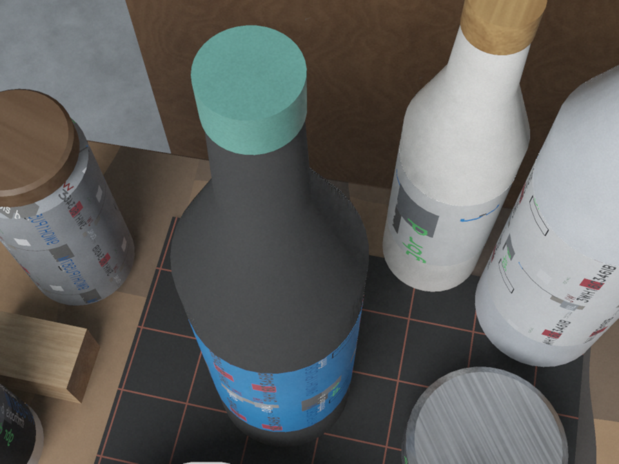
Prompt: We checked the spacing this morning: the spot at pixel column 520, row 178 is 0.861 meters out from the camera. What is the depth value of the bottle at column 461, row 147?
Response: The camera is 0.29 meters from the bottle at column 461, row 147.

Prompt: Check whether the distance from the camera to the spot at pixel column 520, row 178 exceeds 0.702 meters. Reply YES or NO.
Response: YES.

